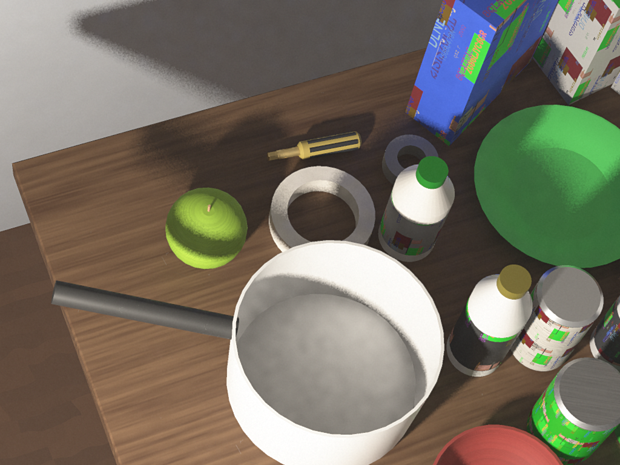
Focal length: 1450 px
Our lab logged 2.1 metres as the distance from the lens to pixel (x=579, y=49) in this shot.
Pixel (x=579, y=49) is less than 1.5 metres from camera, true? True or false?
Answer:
false
